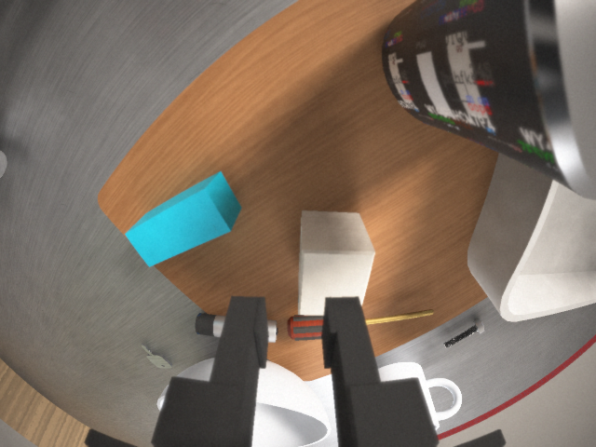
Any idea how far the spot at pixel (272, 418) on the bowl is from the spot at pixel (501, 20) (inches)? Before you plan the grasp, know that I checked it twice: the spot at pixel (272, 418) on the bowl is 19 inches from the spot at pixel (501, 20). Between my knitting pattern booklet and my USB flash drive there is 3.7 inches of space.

19

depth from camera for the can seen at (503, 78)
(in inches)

2.1

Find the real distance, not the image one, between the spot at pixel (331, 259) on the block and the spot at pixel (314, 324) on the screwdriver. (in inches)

4.6

